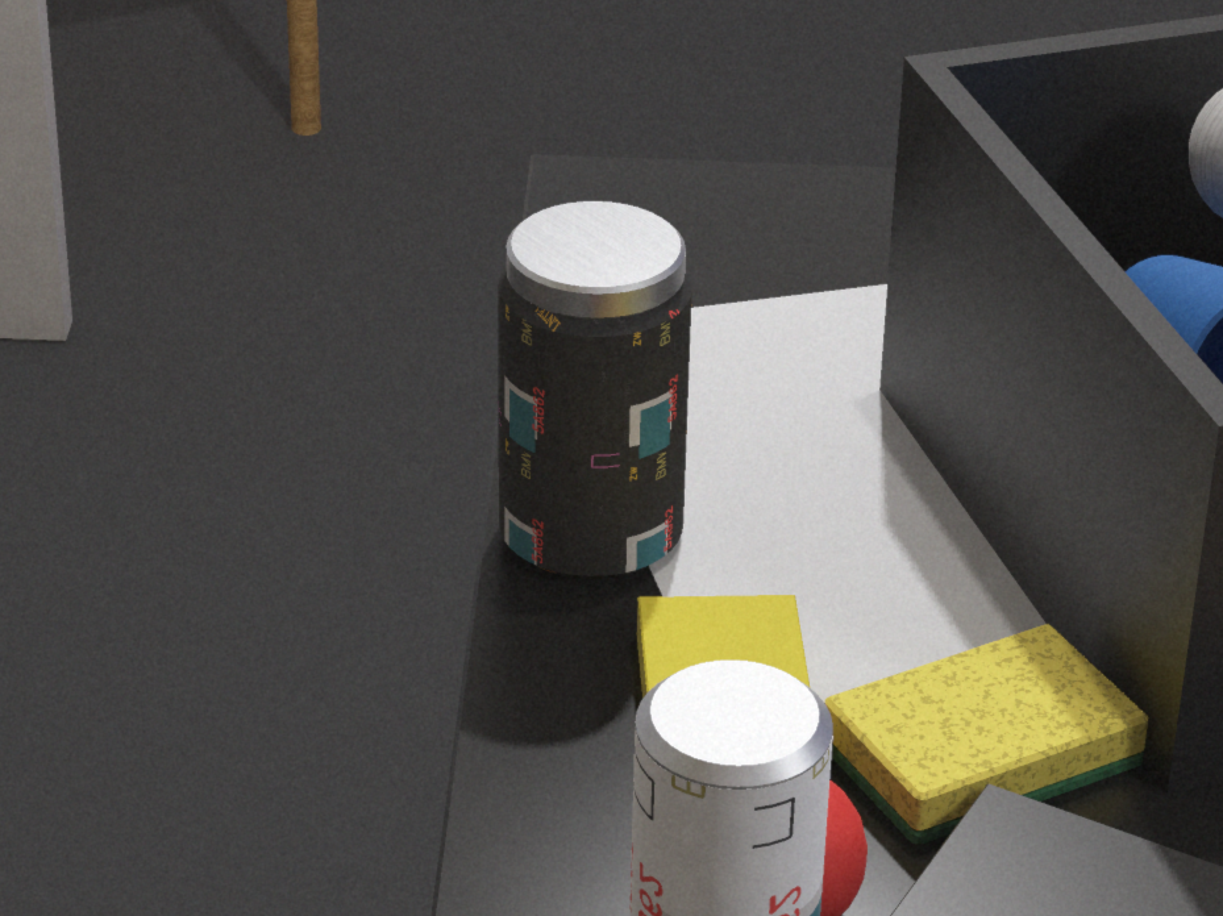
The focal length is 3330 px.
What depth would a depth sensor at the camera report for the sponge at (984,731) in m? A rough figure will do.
1.3 m
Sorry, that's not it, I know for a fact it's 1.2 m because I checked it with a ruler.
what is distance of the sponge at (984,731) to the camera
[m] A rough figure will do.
1.2 m
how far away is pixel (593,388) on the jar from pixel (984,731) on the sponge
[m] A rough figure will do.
0.2 m
